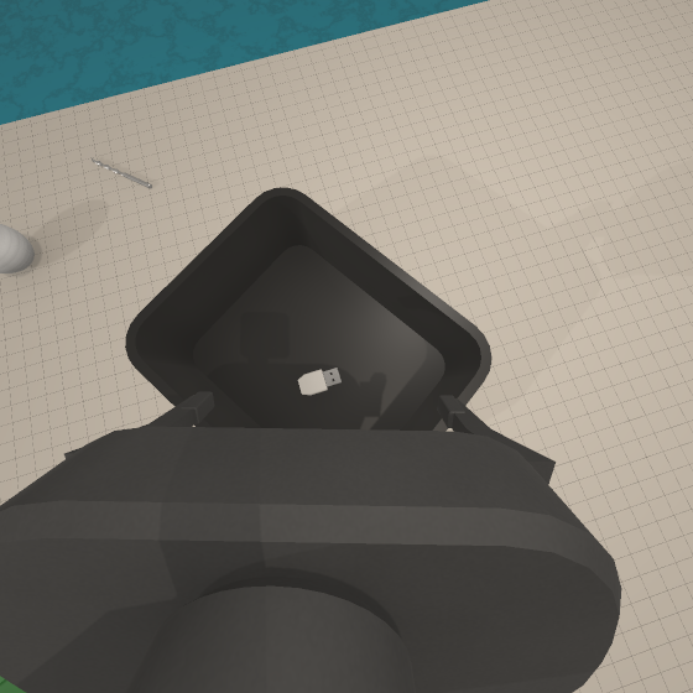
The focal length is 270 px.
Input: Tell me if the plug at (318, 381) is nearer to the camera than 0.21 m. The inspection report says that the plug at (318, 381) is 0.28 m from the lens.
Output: No
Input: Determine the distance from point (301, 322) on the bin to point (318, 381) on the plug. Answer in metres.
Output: ~0.07 m
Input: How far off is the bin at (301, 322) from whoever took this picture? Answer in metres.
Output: ~0.3 m
